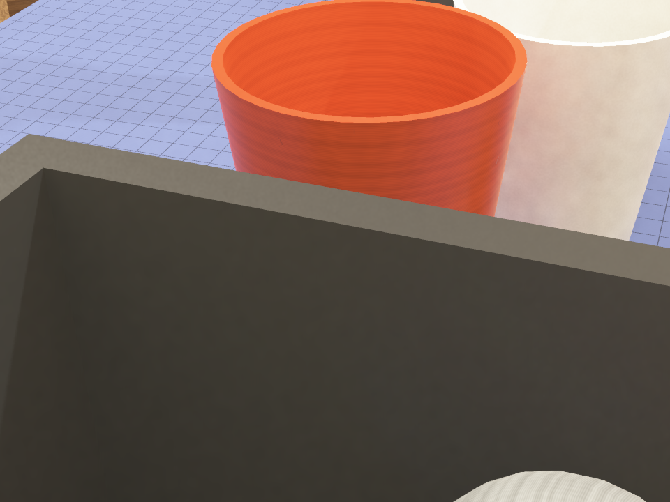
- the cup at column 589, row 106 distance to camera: 34 centimetres
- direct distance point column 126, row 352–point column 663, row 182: 28 centimetres
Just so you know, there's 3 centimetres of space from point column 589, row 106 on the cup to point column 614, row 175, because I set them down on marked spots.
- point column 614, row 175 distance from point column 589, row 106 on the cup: 3 centimetres
